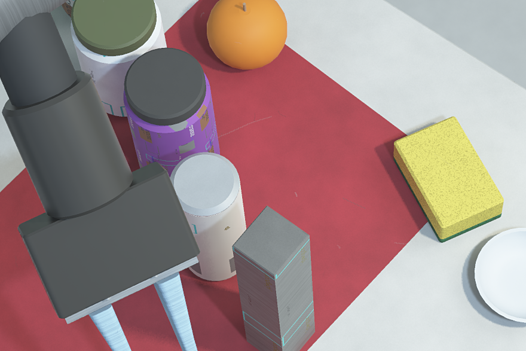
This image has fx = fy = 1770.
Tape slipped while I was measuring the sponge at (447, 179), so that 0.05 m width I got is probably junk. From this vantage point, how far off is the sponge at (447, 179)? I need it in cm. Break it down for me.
Actual size ≈ 6.0 cm
Edge pixels: (414, 197), (480, 160)
Size in pixels = √((480 − 414)² + (197 − 160)²) = 76 px
Distance from the camera = focal length × actual size ÷ size in pixels = 1770 × 6.0 ÷ 76 = 139.7 cm
